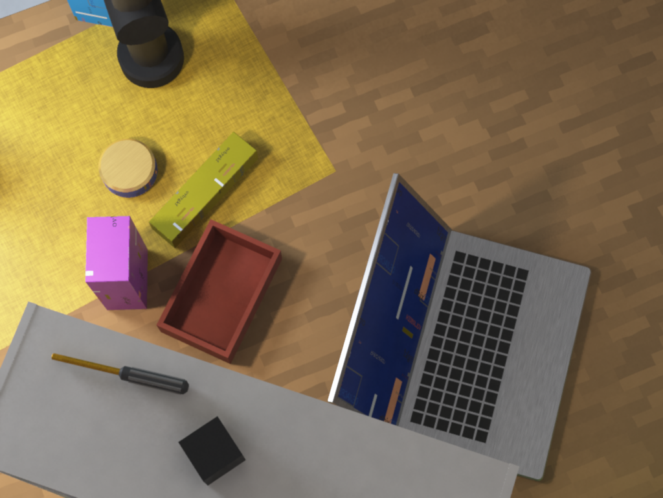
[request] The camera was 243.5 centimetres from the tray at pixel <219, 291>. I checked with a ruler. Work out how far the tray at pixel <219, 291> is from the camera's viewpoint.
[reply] The stated value is 243.5 centimetres.
